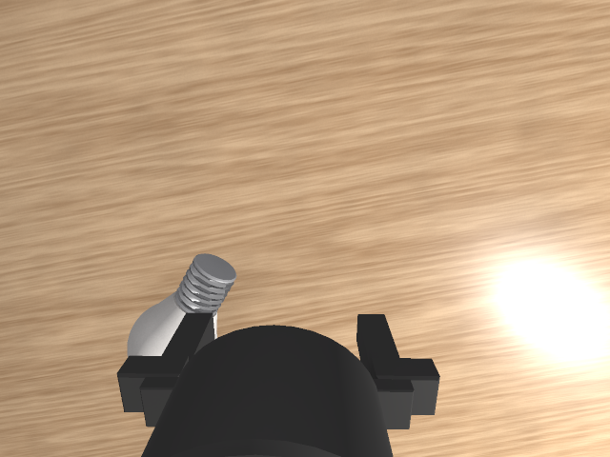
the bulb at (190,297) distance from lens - 19.9 cm
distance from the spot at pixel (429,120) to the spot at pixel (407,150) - 1.9 cm
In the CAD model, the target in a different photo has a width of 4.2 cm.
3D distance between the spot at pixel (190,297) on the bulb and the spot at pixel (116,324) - 8.1 cm
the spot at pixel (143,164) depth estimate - 21.3 cm
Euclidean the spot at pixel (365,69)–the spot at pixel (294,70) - 3.7 cm
